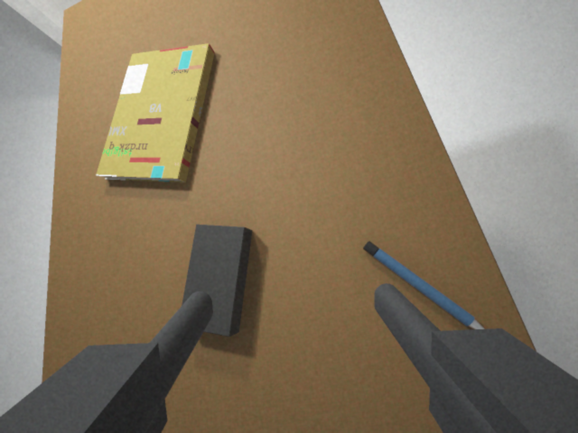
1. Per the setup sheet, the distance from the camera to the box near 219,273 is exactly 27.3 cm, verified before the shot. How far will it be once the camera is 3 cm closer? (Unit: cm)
24.3 cm
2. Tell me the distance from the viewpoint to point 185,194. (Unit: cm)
33.7 cm
